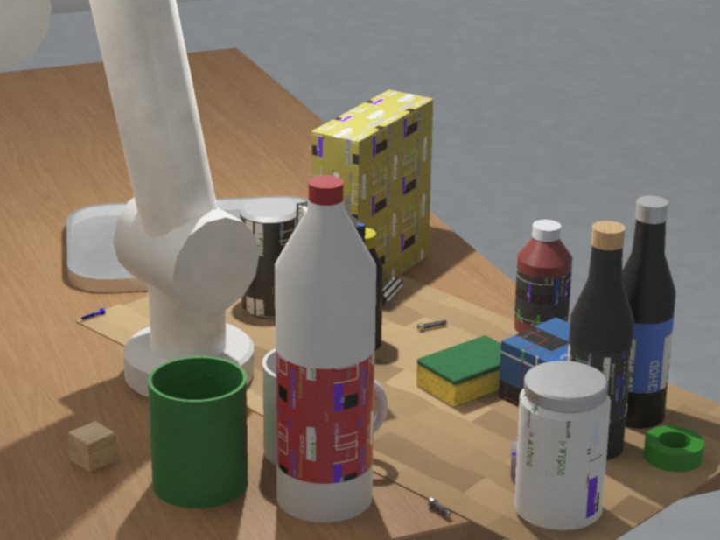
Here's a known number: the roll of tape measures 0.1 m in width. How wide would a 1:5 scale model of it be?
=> 0.02 m
